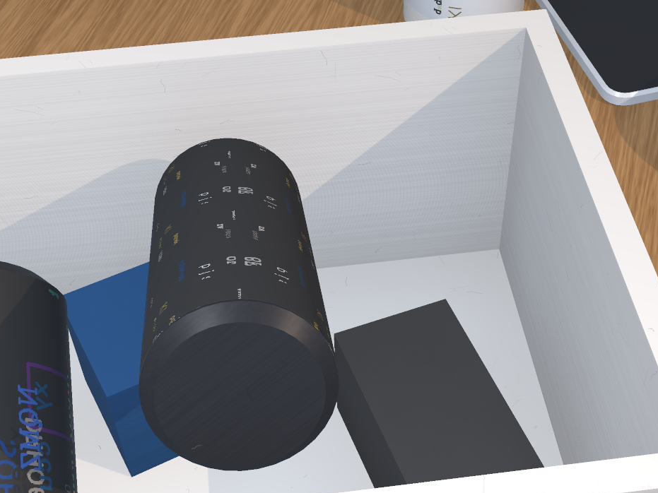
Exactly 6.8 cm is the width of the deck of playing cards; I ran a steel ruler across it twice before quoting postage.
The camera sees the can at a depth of 28.5 cm.
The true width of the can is 5.1 cm.
